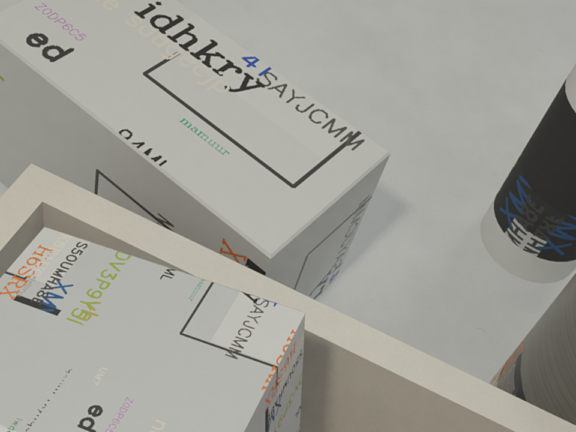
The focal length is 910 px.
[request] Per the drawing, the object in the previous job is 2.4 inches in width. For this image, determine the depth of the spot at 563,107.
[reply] 13 inches
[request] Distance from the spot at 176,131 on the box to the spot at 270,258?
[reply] 2 inches
